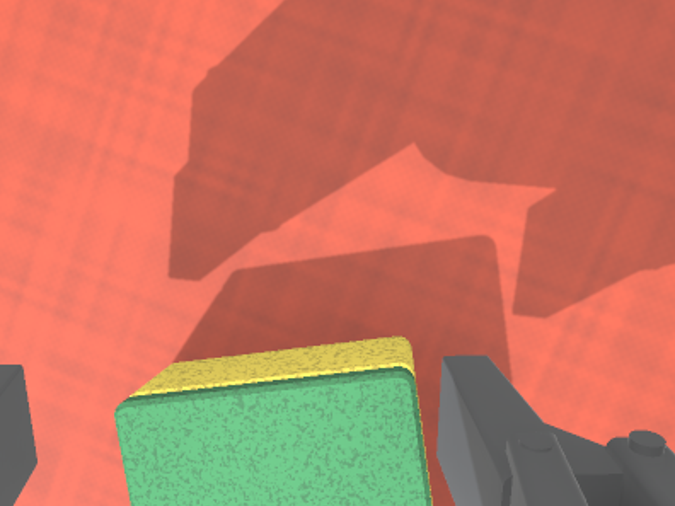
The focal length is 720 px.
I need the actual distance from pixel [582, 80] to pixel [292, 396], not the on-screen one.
Straight-line distance, pixel [582, 80] to pixel [292, 396]: 9.4 centimetres.
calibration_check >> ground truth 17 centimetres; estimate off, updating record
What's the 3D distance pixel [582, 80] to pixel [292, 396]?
The distance from pixel [582, 80] to pixel [292, 396] is 17 centimetres.
